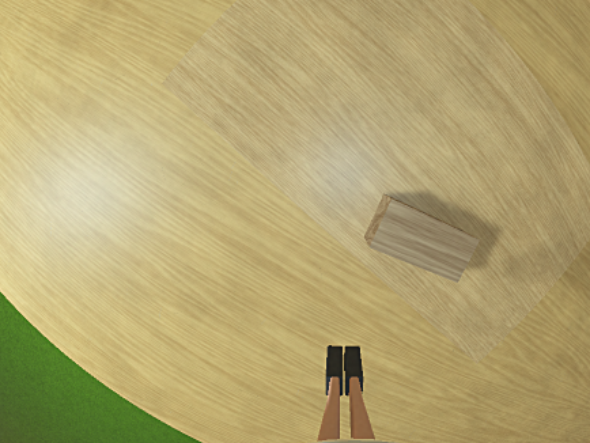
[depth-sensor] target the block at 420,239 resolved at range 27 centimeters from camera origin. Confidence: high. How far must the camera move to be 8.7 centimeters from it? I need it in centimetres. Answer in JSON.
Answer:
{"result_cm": 18.3}
